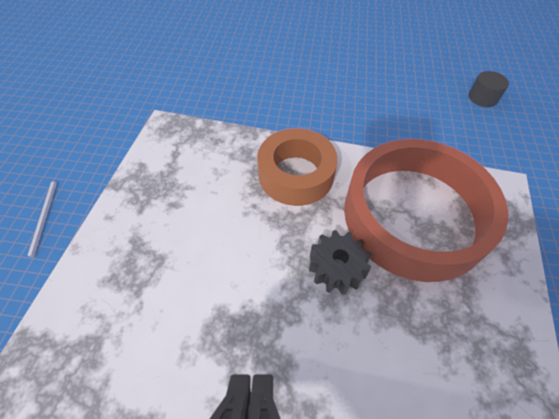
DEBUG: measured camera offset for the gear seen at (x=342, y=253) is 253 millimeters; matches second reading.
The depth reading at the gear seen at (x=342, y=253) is 253 millimeters.
